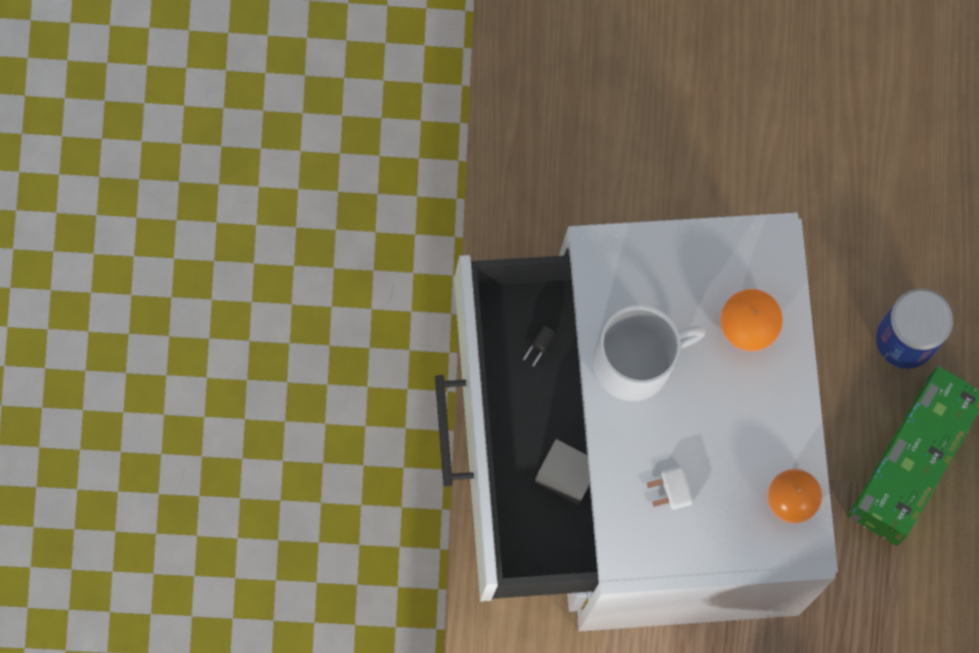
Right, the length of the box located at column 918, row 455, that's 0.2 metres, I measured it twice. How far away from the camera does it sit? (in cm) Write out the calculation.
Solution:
Physical size = 20.0 cm (given)
Edges: (873, 531), (962, 380)
Apparent size = √((962 - 873)² + (531 - 380)²) = 175 px
Focal length ≈ 3480 px
Distance from the camera = focal length × physical size / apparent size = 3480 × 20.0 / 175 = 397.7 cm
